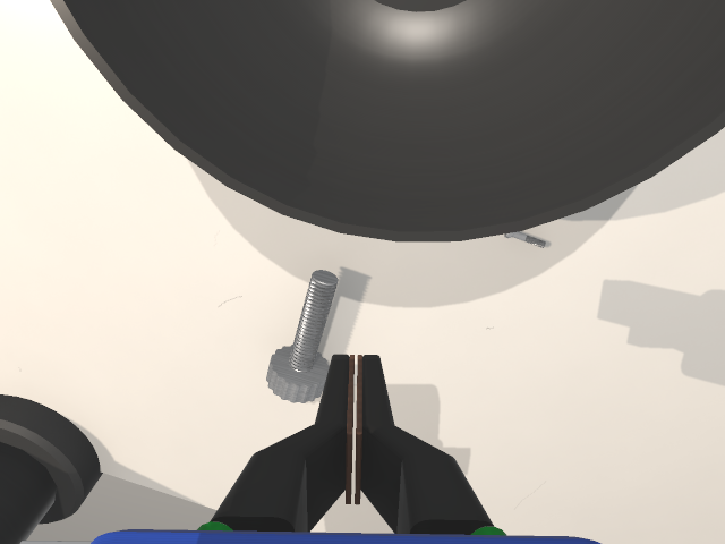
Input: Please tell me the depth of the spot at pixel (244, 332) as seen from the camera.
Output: 245 millimetres
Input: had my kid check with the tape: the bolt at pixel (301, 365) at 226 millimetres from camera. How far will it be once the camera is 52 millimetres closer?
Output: 174 millimetres
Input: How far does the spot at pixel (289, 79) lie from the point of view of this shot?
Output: 161 millimetres
